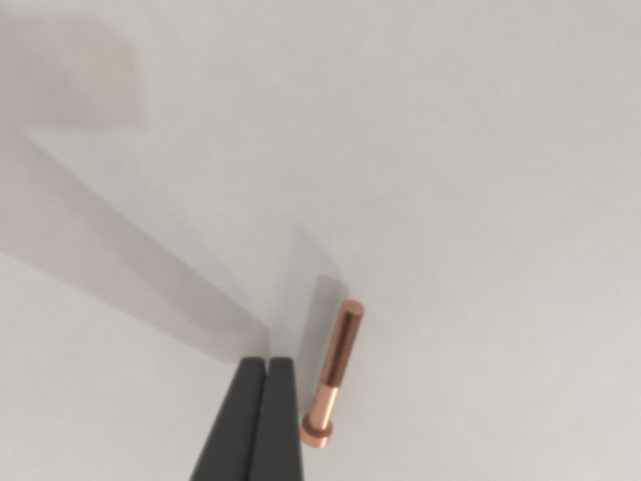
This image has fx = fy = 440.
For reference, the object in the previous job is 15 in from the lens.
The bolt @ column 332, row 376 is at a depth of 3.8 in.
